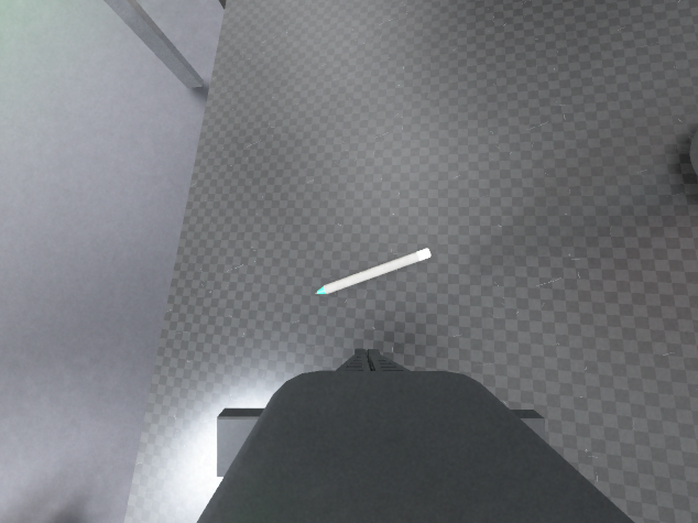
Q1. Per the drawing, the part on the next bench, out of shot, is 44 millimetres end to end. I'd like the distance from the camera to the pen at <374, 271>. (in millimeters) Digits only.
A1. 239

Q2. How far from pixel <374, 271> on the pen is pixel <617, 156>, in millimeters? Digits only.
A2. 236

